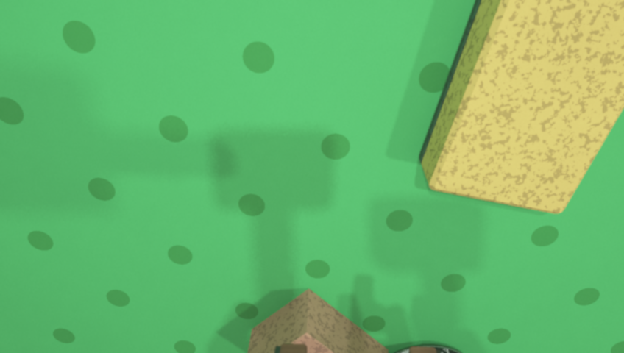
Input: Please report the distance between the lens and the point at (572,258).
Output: 24 centimeters.
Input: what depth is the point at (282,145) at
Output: Looks like 22 centimeters.
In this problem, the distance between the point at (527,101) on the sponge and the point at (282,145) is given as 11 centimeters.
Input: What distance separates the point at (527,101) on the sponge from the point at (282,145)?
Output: 11 centimeters
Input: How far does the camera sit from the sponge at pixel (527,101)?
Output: The depth is 18 centimeters.
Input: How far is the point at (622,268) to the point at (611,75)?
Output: Straight line: 14 centimeters.
